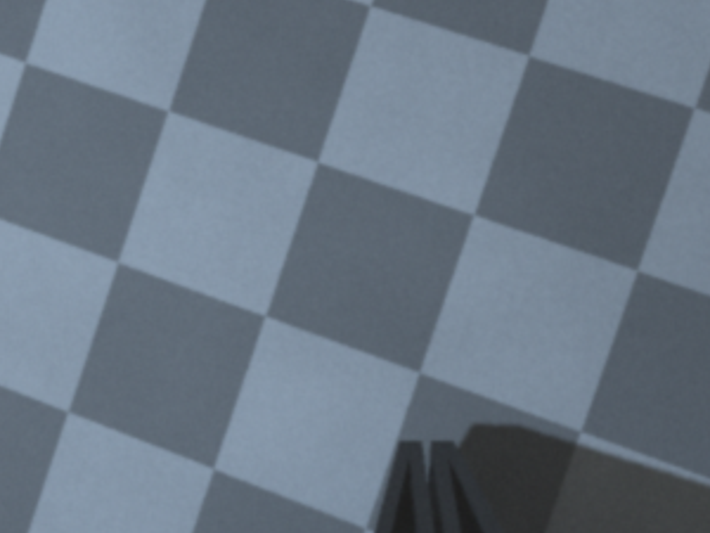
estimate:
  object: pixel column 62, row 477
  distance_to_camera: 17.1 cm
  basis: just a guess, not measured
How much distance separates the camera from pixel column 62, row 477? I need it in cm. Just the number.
12.7
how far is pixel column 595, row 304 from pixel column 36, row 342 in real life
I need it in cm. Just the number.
7.7
